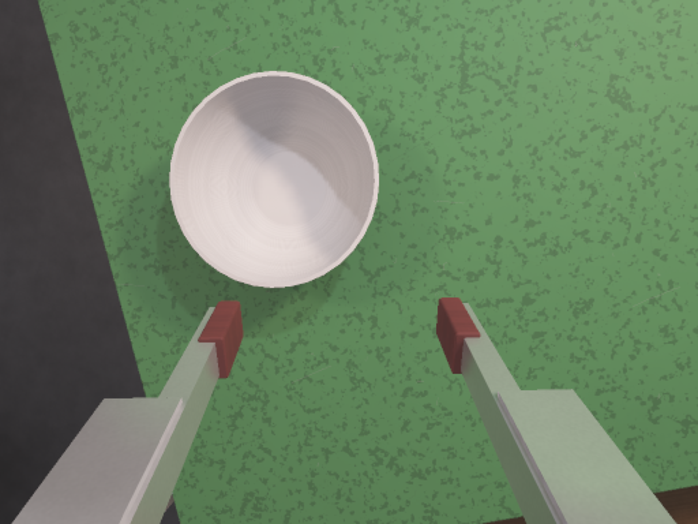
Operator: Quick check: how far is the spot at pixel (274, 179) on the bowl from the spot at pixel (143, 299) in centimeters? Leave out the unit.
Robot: 15
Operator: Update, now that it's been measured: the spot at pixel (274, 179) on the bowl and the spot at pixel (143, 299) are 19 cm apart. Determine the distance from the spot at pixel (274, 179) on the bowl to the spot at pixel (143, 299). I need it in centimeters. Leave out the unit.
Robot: 19
